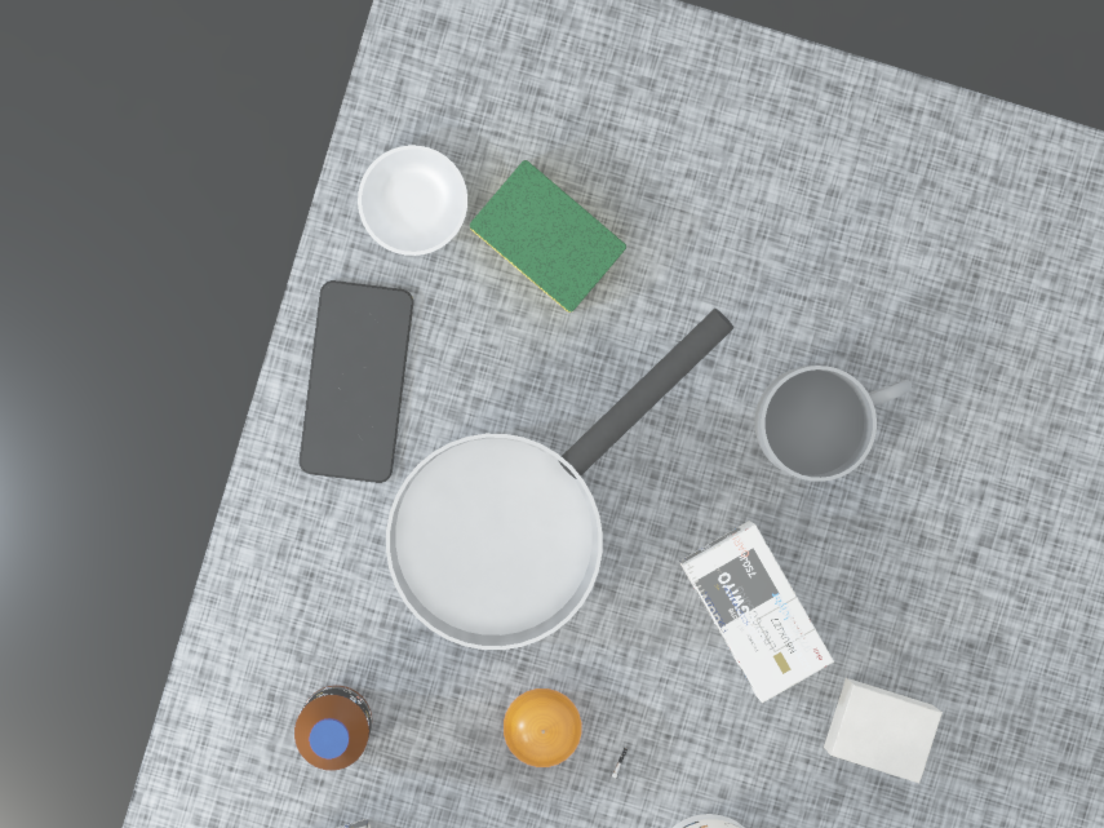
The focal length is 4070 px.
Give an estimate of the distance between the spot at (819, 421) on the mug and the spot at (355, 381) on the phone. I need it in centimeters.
37cm

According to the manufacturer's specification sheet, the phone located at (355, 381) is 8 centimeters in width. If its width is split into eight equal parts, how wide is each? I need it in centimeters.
1cm

